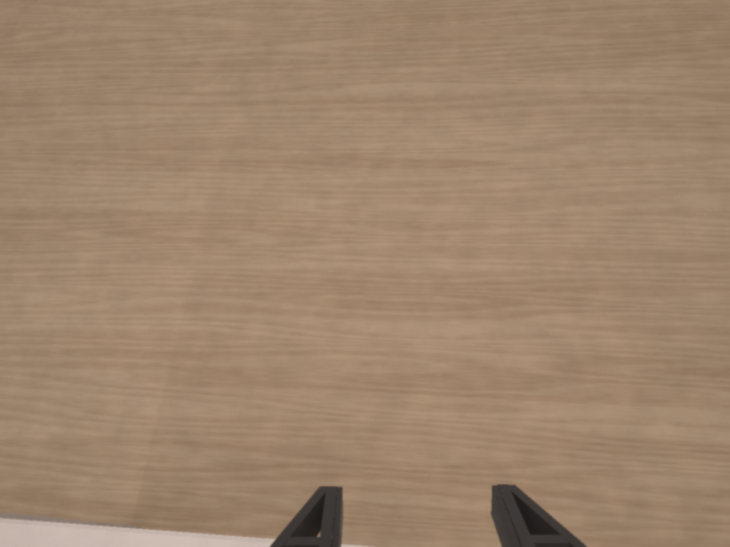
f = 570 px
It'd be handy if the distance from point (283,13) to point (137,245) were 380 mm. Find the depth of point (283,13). 1612 mm.
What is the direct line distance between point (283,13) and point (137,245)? 795 mm.
